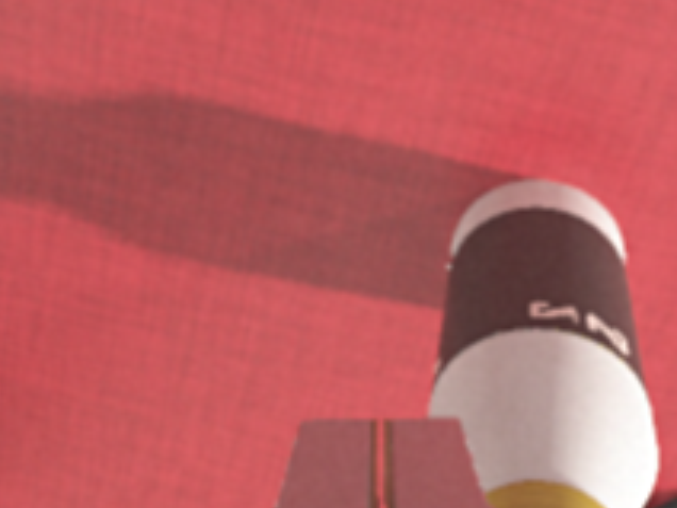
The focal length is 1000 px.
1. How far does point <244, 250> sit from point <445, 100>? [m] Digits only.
0.074
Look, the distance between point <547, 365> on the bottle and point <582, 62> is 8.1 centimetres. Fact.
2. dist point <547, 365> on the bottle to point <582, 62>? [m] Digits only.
0.081
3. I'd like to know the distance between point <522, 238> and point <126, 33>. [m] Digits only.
0.107
